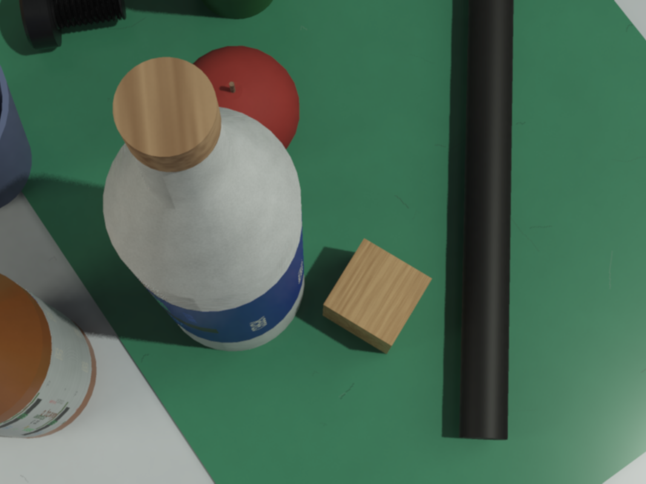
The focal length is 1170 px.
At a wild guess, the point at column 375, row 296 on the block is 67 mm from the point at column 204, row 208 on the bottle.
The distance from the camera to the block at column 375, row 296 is 589 mm.
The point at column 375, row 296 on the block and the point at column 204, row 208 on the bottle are 208 mm apart.
